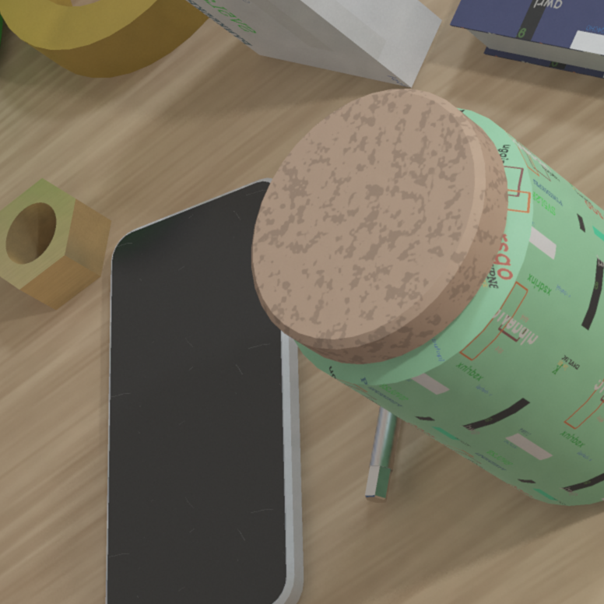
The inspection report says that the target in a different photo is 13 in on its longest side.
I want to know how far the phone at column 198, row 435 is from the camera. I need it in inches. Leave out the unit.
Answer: 31.7
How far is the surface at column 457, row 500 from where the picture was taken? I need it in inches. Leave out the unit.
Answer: 29.2
